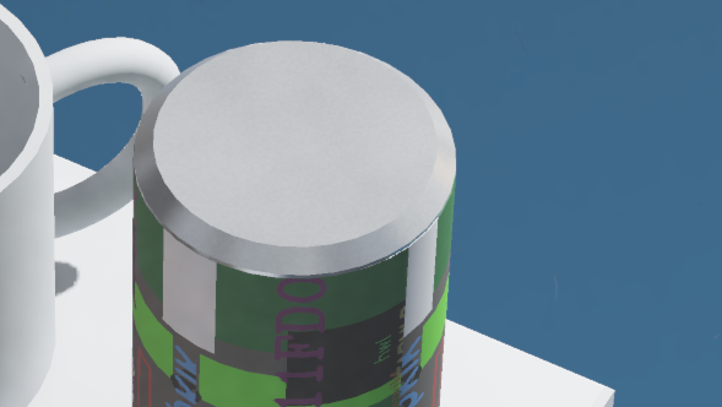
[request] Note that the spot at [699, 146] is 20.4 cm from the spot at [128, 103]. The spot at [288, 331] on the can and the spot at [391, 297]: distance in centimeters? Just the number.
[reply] 1.7
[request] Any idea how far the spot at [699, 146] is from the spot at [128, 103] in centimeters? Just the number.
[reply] 20.4
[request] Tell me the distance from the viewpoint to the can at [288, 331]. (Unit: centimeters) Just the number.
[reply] 83.3
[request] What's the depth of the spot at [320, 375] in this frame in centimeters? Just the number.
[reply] 84.1
